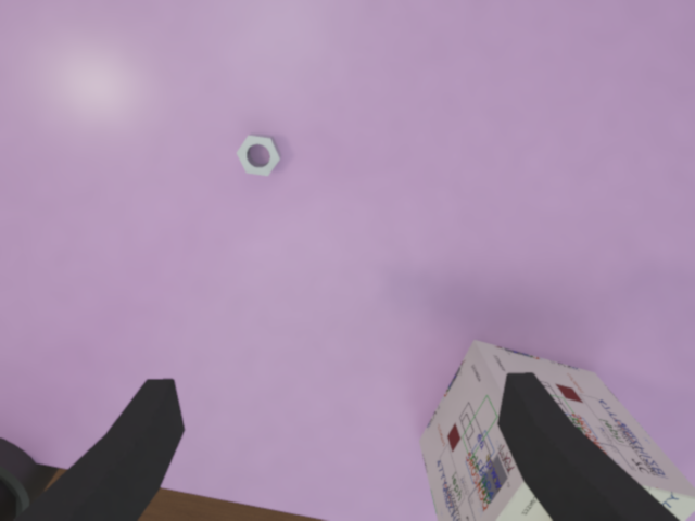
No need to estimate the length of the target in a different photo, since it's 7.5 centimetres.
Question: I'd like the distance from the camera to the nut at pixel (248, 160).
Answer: 21.9 centimetres

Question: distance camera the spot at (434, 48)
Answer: 20.8 centimetres

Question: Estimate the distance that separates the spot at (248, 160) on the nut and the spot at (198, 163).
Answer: 3 centimetres

